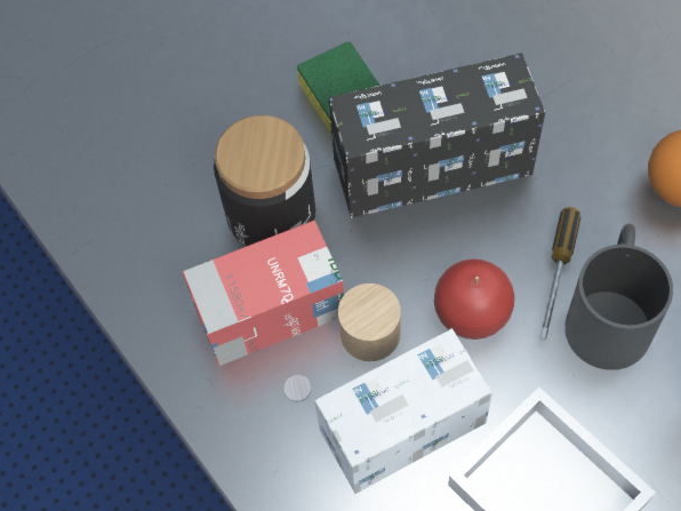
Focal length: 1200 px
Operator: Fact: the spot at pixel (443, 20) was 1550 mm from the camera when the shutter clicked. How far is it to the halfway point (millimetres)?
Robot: 775 mm
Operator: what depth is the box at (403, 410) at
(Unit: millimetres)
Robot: Approximately 1213 mm
